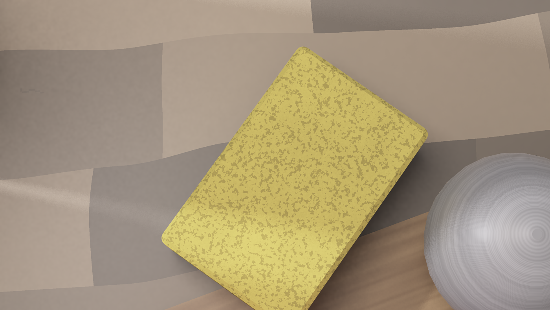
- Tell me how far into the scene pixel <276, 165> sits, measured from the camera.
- around 40.6 cm
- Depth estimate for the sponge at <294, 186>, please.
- around 40.5 cm
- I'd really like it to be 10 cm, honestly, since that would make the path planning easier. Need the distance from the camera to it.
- around 40.5 cm
